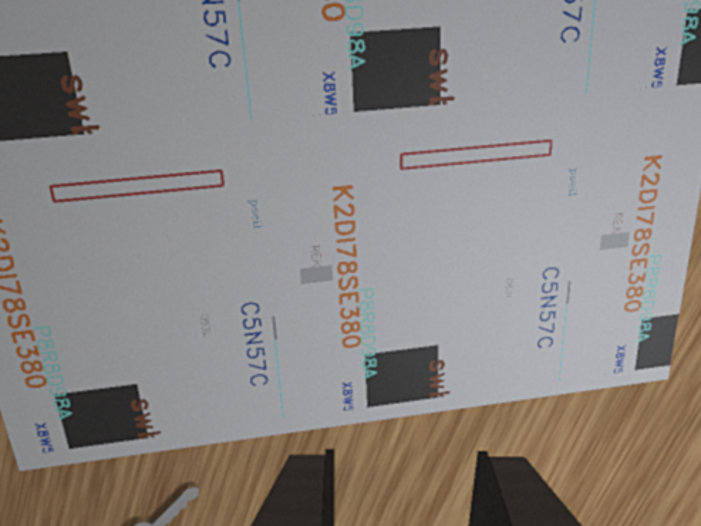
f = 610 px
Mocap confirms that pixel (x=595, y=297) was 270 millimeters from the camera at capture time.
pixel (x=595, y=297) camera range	270 millimeters.
